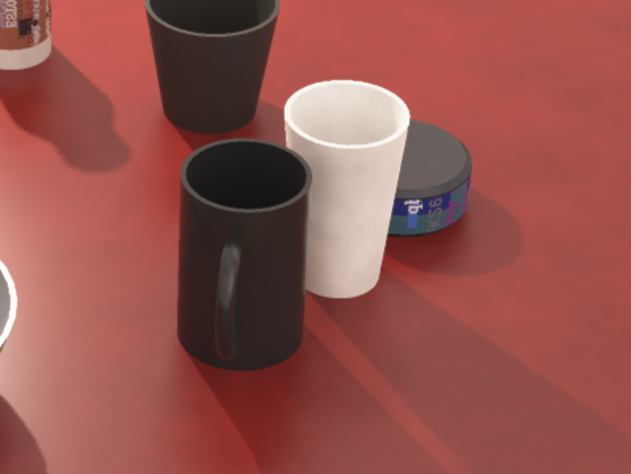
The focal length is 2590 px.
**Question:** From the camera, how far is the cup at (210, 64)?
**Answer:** 160 centimeters.

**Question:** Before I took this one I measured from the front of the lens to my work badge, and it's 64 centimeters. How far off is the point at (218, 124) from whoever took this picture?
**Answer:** 164 centimeters.

